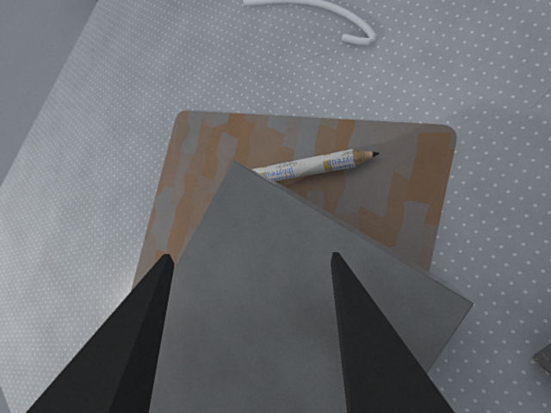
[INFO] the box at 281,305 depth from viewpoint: 172 mm
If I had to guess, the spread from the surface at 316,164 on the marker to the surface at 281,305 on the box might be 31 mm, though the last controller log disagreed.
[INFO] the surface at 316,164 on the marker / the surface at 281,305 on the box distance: 128 mm
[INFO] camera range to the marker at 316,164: 255 mm
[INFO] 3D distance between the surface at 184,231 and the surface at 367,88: 234 mm
